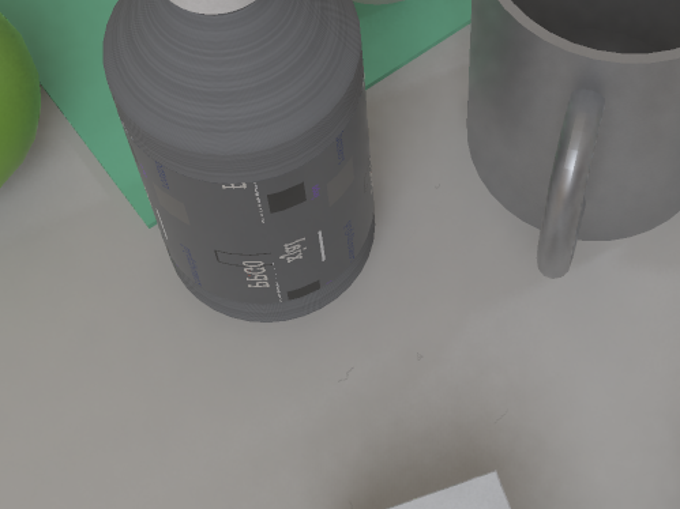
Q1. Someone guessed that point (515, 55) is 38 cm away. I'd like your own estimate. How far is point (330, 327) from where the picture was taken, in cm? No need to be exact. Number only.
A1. 49

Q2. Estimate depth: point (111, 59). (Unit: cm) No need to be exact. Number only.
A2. 40

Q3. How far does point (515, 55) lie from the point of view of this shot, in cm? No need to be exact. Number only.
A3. 42

